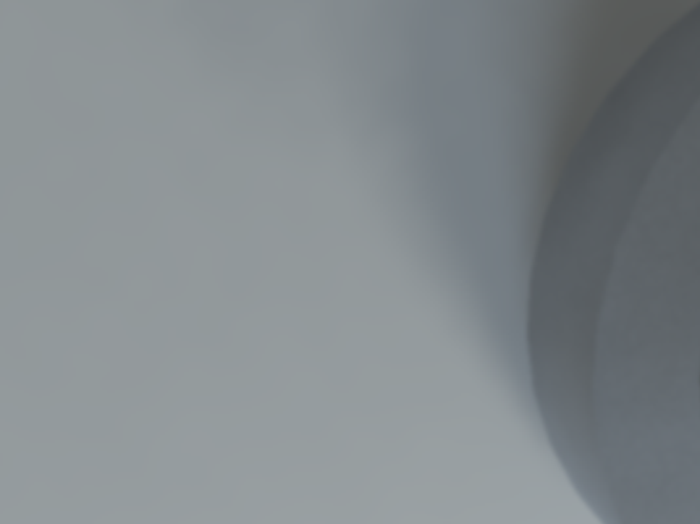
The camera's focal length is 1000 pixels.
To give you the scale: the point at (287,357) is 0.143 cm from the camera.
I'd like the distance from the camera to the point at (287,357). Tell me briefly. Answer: 0.143 cm can't be right. It looks like about 0.143 meters.
